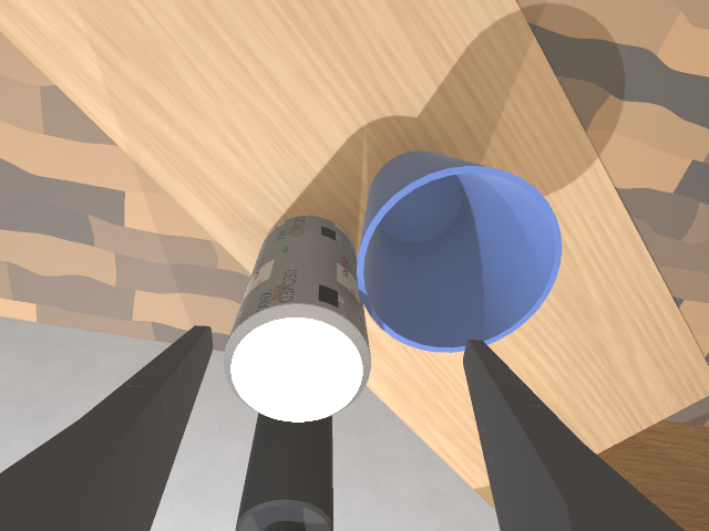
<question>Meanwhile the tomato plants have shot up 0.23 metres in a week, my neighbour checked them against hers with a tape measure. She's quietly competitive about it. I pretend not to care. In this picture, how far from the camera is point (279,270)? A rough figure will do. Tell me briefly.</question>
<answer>Looks like 0.21 metres.</answer>
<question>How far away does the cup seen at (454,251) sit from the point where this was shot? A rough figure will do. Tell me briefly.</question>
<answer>It's 0.27 metres away.</answer>
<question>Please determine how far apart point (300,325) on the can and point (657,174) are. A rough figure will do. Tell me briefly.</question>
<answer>It comes to 0.26 metres.</answer>
